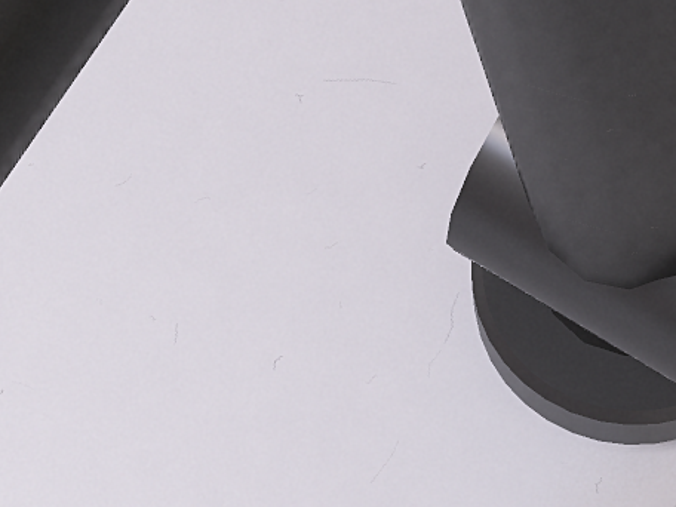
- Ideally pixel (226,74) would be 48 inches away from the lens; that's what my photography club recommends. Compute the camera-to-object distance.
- 42.3 inches
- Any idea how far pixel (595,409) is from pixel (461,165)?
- 4.7 inches
